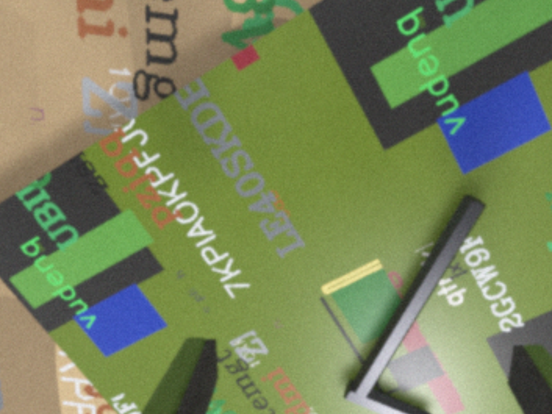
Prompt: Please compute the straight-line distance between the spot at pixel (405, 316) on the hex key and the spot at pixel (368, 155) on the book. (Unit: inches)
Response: 1.9 in

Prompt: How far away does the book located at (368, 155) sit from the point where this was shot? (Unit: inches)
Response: 5.4 in

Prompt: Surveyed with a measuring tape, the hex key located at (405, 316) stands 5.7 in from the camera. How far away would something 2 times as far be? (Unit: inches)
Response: 11.4 in

